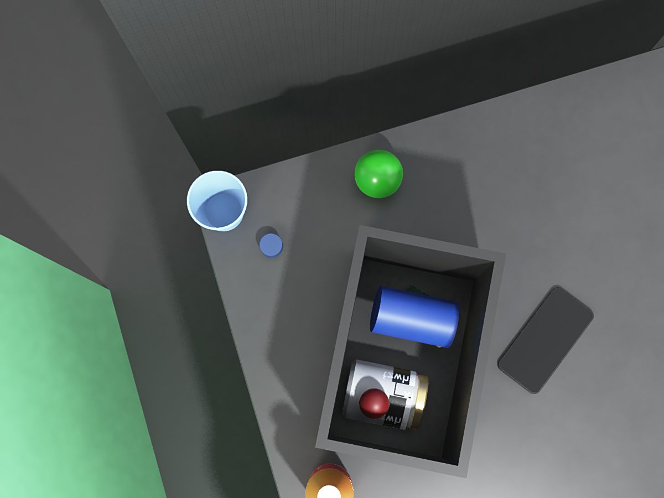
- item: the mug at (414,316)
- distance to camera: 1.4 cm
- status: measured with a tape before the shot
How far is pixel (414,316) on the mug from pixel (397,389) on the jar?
0.11 m.
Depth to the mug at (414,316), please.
That 1.4 cm doesn't fit this picture. I'd estimate 1.45 m.
